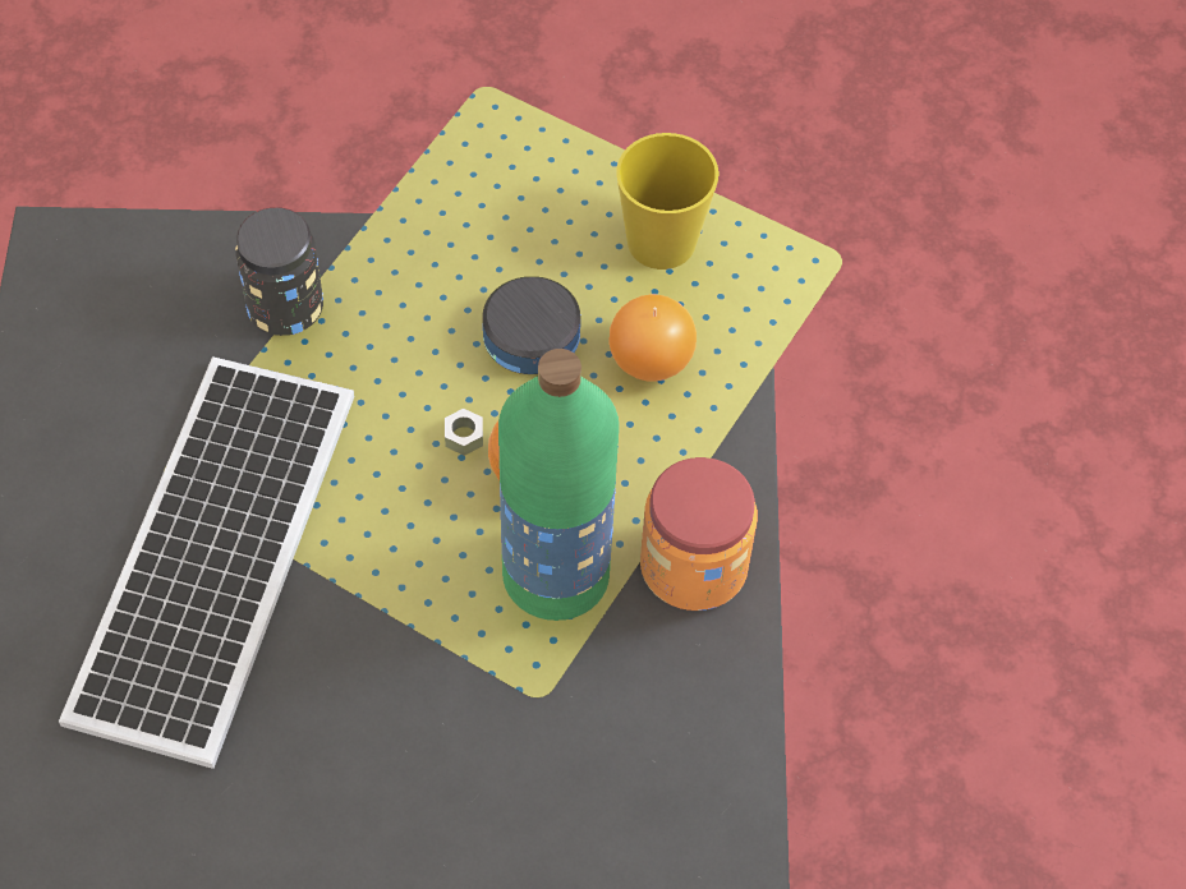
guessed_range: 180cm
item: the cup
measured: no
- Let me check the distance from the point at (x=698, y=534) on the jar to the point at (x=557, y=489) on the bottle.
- 15cm.
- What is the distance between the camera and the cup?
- 191cm.
